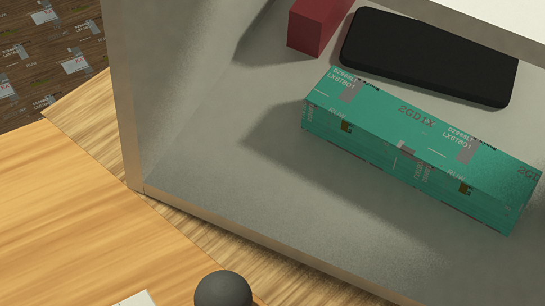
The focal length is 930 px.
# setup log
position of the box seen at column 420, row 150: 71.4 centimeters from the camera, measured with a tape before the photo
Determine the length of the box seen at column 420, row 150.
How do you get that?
Depth = 71.4 cm (as stated)
Edge pixels: (311, 91), (526, 205)
Size in pixels = √((526 − 311)² + (205 − 91)²) = 243 px
Physical size = depth × size in pixels / focal length = 71.4 × 243 / 930 = 18.7 cm
